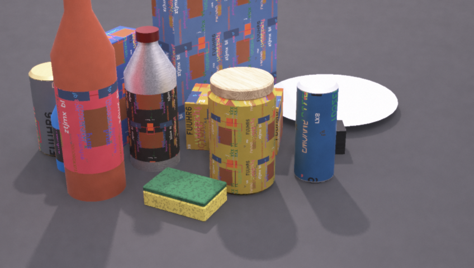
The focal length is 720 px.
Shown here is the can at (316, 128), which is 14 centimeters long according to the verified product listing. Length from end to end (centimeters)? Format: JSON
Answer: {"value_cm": 14}
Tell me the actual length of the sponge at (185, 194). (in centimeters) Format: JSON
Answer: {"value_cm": 9.8}
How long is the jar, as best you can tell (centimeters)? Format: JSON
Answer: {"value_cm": 16.2}
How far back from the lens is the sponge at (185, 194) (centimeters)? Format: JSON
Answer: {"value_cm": 87.4}
